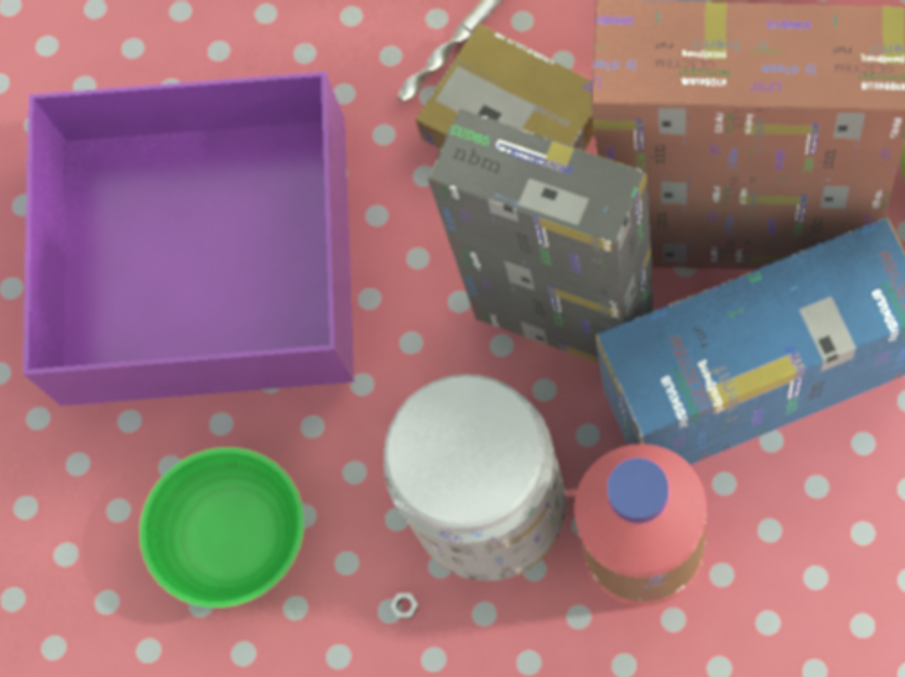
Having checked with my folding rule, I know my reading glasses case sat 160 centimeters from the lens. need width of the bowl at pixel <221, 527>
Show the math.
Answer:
Depth ≈ 96.4 cm
Opposite edges: (140, 527), (301, 527)
Size in the image = 301 - 140 = 161 px
Focal length ≈ 1760 px
Actual size = depth × size in the image / focal length = 96.4 × 161 / 1760 = 8.8 cm
